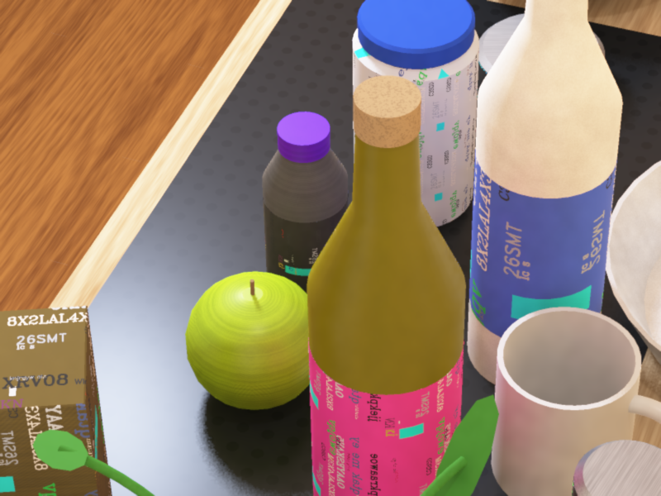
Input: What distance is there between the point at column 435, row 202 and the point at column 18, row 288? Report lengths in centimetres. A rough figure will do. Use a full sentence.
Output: The segment joining the point at column 435, row 202 and the point at column 18, row 288 has a length of 104 centimetres.
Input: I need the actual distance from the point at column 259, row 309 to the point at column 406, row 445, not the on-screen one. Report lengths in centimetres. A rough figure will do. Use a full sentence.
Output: The 3D distance between the point at column 259, row 309 and the point at column 406, row 445 comes to 16 centimetres.
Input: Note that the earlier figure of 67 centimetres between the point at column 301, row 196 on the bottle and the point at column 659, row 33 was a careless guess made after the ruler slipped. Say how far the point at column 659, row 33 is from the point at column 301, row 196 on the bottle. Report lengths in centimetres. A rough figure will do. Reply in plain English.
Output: Straight-line distance, the point at column 301, row 196 on the bottle to the point at column 659, row 33: 38 centimetres.
